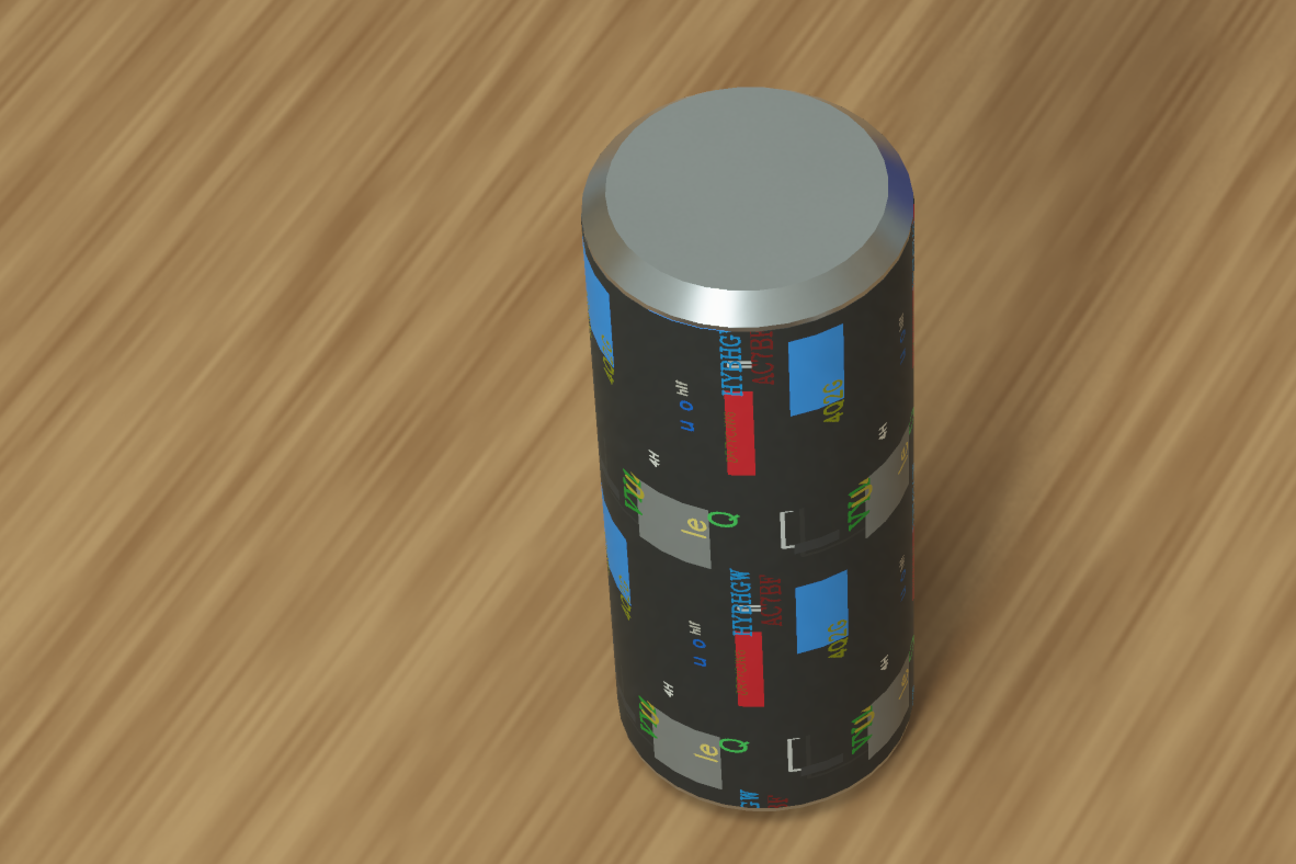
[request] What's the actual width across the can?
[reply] 5.2 centimeters
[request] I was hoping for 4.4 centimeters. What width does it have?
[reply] 5.2 centimeters
